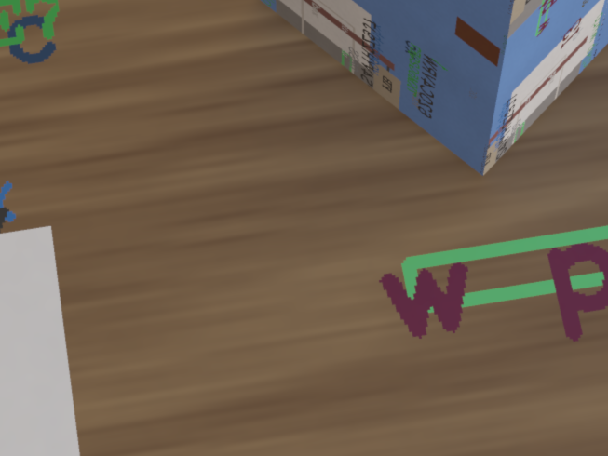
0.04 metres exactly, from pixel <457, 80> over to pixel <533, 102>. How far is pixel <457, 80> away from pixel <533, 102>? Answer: 0.04 metres.
